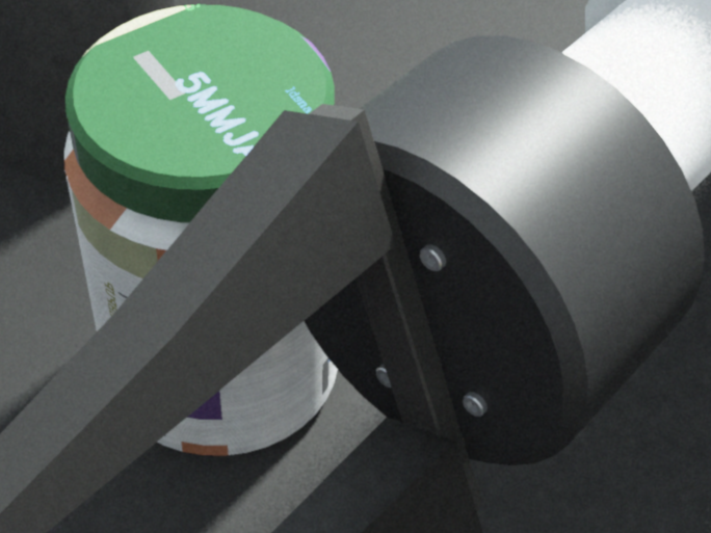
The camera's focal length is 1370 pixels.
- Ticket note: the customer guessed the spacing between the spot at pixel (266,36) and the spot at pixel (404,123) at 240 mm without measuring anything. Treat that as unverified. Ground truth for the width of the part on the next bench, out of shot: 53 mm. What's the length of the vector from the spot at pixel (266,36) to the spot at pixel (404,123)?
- ~94 mm.
